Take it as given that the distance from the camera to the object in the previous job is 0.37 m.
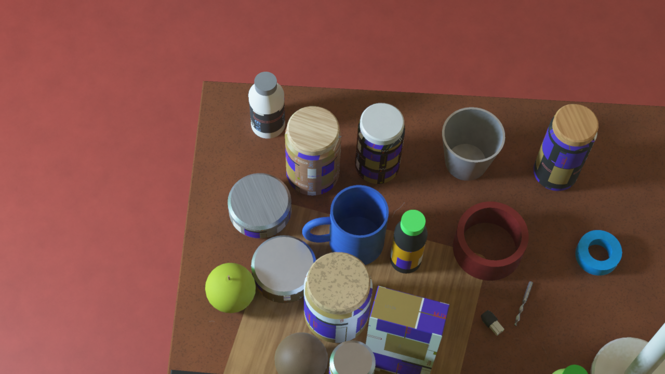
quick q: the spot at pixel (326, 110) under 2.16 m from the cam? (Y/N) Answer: Y.
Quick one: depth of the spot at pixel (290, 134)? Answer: 1.44 m.
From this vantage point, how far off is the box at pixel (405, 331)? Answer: 1.28 m.
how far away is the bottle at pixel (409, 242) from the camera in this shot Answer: 1.41 m.
